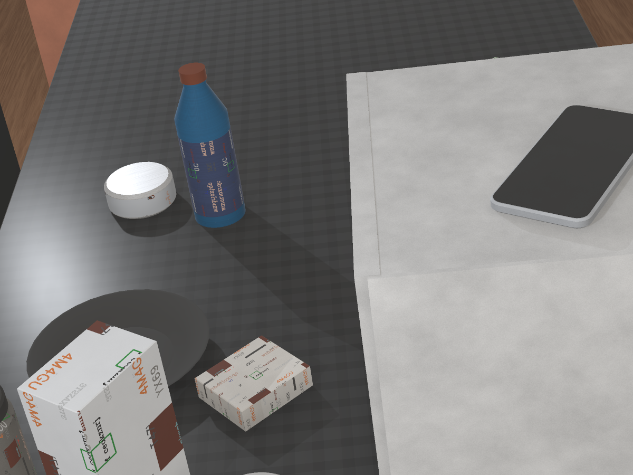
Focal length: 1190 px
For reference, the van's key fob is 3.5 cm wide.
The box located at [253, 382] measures 9 cm across.
